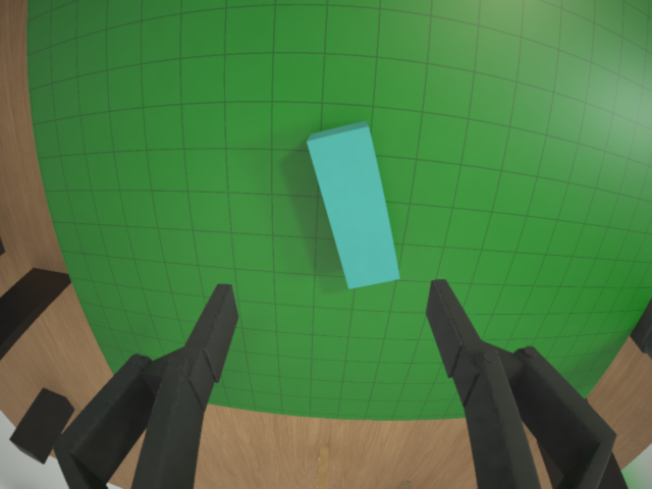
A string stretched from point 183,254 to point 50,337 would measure 221 centimetres.
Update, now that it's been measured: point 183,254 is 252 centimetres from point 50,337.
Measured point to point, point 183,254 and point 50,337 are 252 centimetres apart.
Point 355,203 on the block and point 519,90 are 18 centimetres apart.
